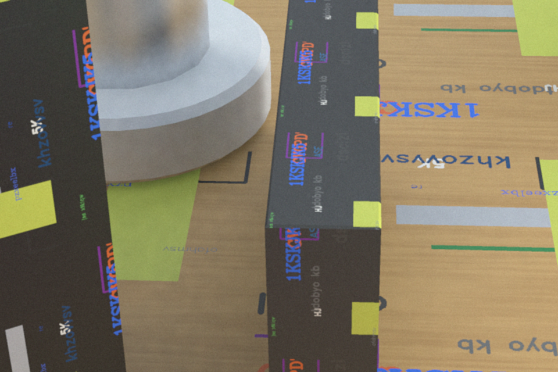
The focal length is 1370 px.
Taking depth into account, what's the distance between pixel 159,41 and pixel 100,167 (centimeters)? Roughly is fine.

20 centimetres

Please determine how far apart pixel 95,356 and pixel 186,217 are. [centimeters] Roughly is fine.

14 centimetres

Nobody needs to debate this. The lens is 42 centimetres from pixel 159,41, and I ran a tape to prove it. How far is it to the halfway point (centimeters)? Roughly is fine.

21 centimetres

